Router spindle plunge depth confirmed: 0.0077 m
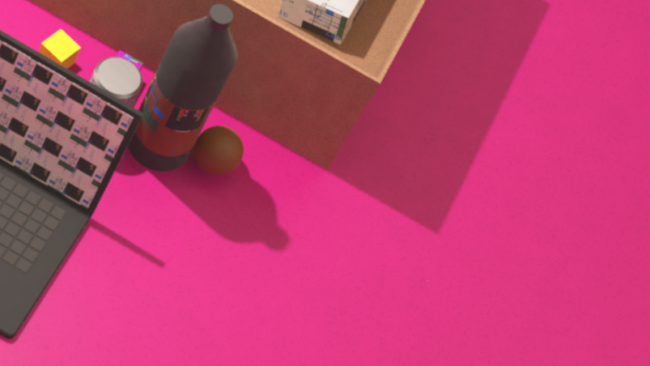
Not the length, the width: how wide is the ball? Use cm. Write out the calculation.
Distance ≈ 302.3 cm
Edge pixels: (194, 150), (243, 150)
Apparent size = 243 − 194 = 49 px
Focal length ≈ 2250 px
Real size = distance × apparent size / focal length = 302.3 × 49 / 2250 = 6.6 cm
